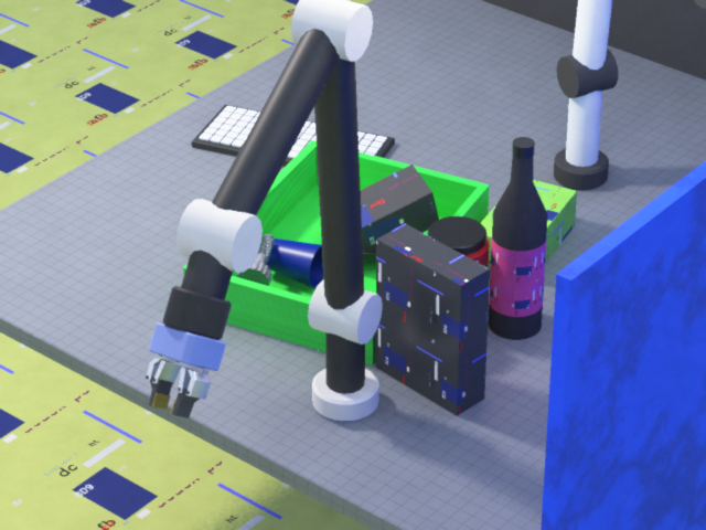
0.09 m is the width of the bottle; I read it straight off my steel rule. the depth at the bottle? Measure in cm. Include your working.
Actual size = 9.0 cm, as given
Endpoints: (492, 237), (545, 239)
Size in pixels = √((545 - 492)² + (239 - 237)²) = 53 px
Focal length ≈ 2210 px
Distance = focal length × actual size / size in pixels = 2210 × 9.0 / 53 = 375.3 cm
